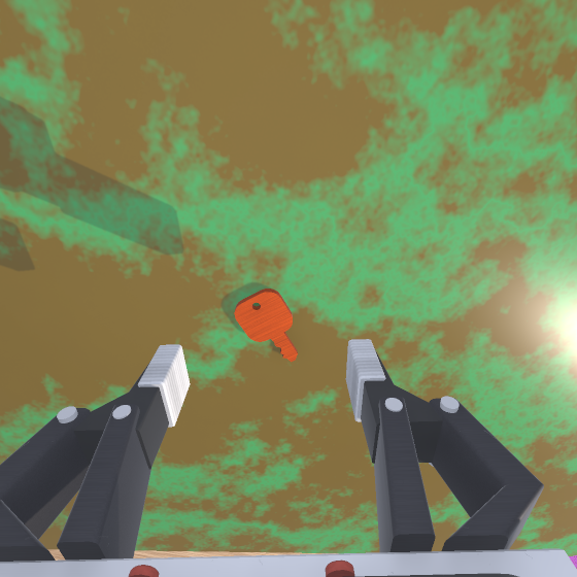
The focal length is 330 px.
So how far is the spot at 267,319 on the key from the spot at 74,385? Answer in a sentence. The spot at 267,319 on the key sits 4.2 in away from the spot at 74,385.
The answer is 4.2 in.
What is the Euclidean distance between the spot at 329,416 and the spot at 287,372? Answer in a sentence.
It comes to 1.6 in.
